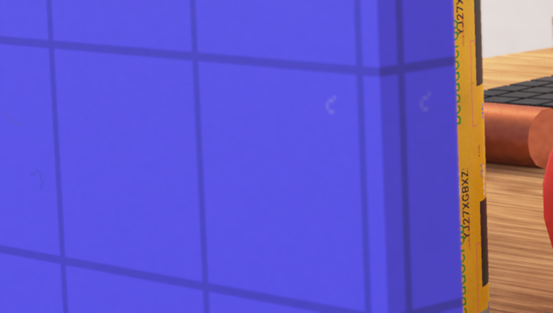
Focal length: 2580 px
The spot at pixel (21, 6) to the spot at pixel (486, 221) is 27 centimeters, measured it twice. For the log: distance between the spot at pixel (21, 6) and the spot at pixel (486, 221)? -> 27 centimeters
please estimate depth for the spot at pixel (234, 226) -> 50.6 centimeters
